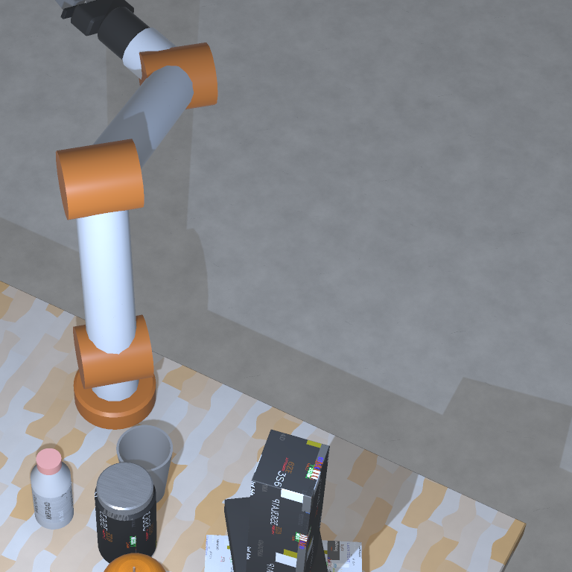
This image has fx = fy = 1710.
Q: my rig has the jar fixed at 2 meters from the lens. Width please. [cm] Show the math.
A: Distance from the camera ~ 200.0 cm (from the question)
Edges: (95, 513), (155, 509)
Span in pixels = sqrt((155 - 95)**2 + (513 - 509)**2) = 60 px
Physical span = distance from the camera * span in pixels / focal length = 200.0 * 60 / 1710 = 7.0 cm
